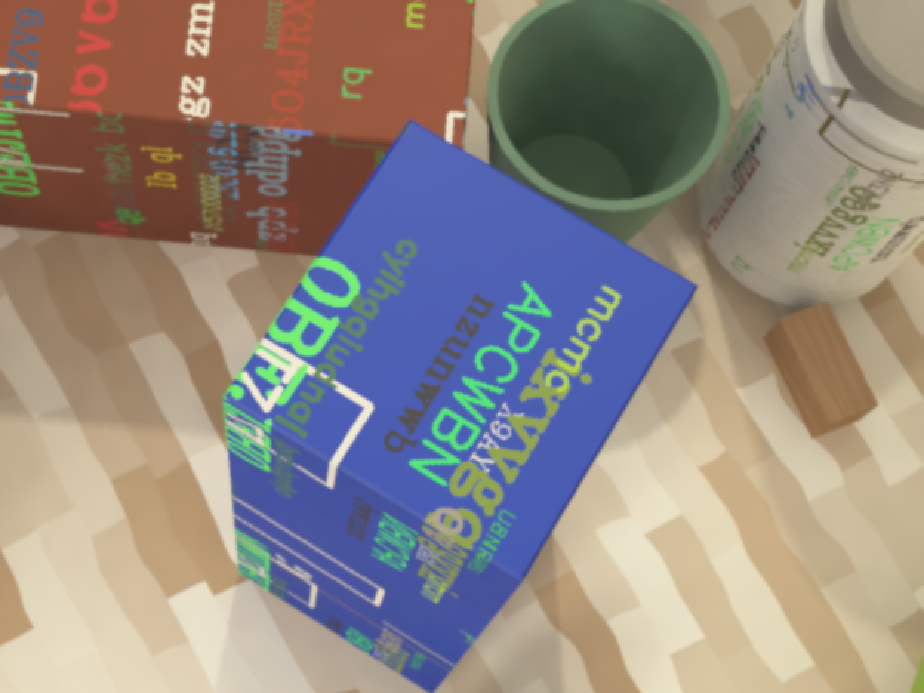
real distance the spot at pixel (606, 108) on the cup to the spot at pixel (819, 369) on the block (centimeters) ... 10.4
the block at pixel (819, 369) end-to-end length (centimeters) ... 3.7
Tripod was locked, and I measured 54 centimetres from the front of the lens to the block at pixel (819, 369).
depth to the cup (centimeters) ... 56
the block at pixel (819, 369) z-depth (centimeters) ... 54
